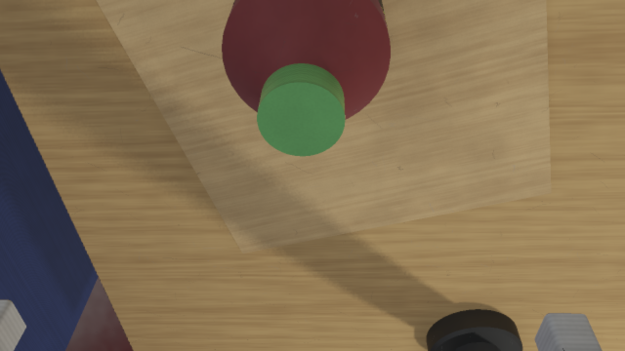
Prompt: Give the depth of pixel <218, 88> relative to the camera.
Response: around 344 millimetres

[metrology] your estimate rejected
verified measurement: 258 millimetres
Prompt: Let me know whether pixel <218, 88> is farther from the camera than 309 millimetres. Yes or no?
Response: no

